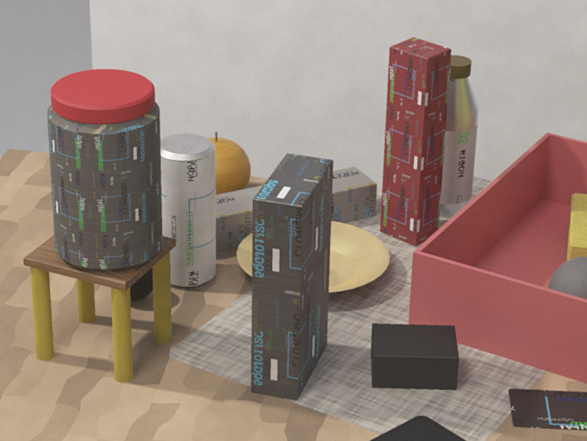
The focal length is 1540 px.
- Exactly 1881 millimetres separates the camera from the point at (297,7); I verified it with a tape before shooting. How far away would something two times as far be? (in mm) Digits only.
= 3762
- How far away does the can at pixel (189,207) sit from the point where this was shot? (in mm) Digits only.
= 1385
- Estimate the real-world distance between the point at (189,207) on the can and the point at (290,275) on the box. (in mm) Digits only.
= 202
